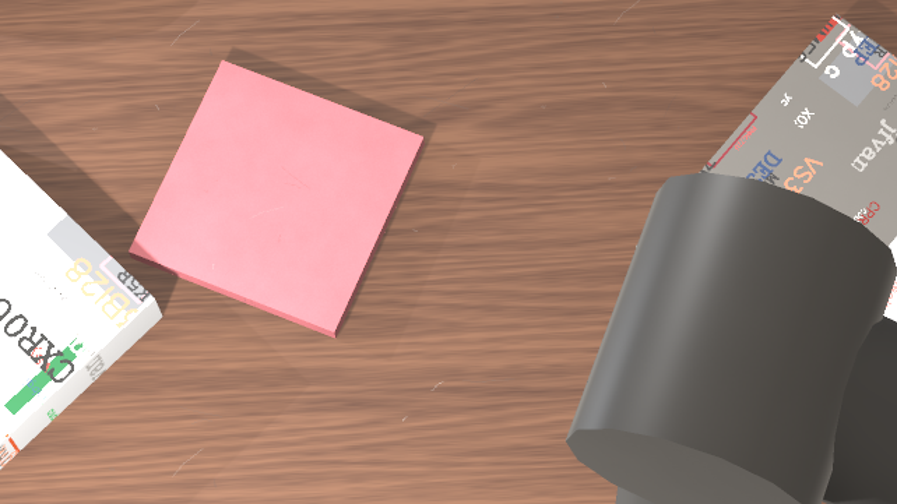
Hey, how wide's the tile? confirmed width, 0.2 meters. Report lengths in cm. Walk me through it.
Real span = 20.0 cm (as stated)
Answer: 20.0 cm
